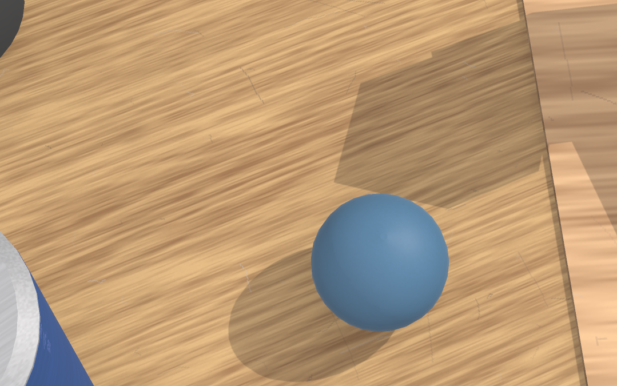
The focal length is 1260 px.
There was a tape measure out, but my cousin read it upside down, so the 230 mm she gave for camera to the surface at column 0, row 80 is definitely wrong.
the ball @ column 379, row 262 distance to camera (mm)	371
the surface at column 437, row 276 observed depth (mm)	379
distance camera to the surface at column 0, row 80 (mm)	443
